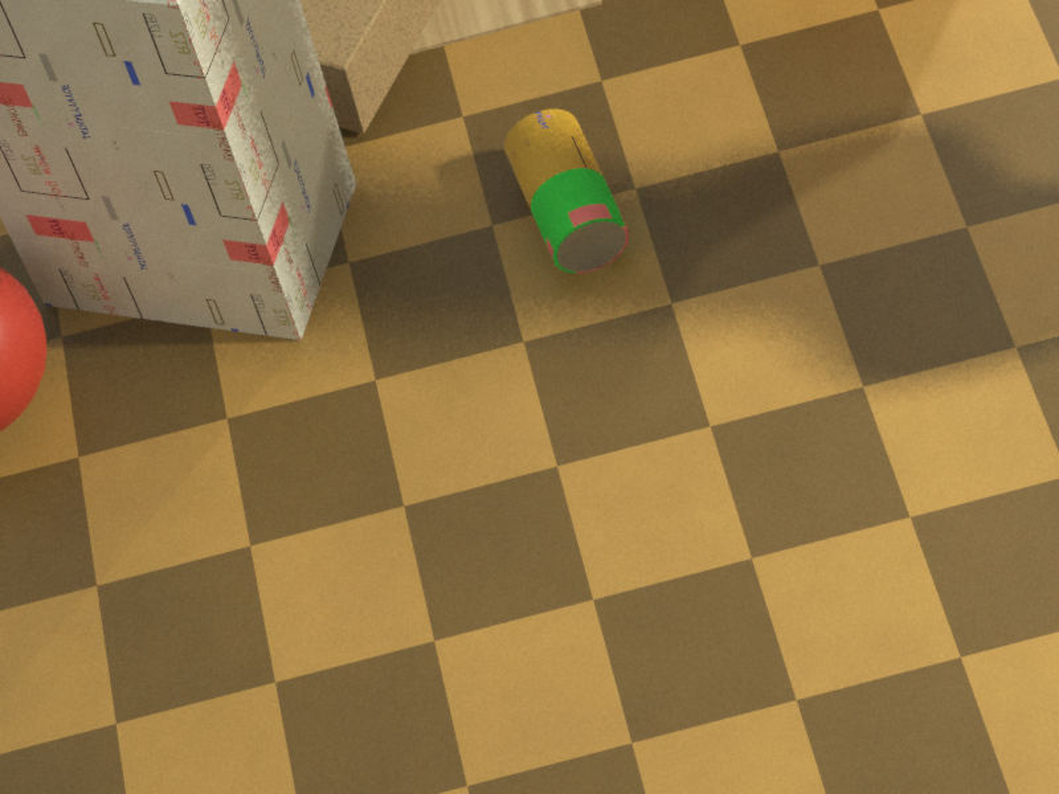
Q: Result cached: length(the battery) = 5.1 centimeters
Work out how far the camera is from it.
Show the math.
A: Physical span = 5.1 cm (your figure)
Opposite edges: (531, 116), (600, 267)
Span in the image = sqrt((600 - 531)^2 + (267 - 116)^2) = 166 px
Focal length: about 2560 px
Depth = focal length * physical span / span in the image = 2560 * 5.1 / 166 = 78.7 cm
